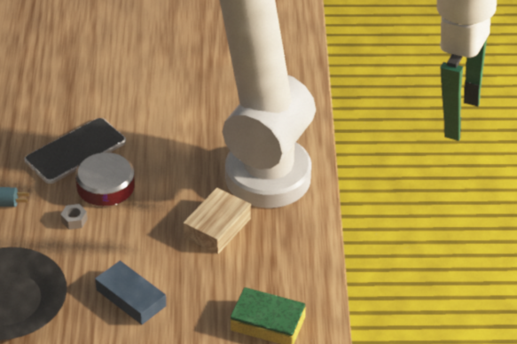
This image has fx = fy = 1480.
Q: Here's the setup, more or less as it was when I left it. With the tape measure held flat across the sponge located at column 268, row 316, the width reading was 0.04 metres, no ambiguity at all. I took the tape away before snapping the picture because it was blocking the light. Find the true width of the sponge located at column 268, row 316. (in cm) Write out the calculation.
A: Real size = 4.0 cm (given)
No estimate is needed, so the answer is 4.0 cm.
